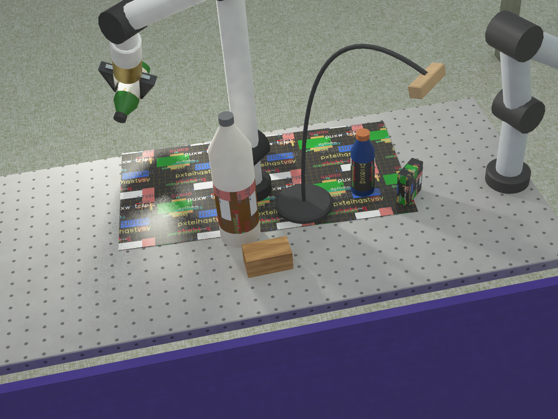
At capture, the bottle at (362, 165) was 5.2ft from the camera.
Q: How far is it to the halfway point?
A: 2.6ft
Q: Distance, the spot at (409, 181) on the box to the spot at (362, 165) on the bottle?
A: around 0.3ft
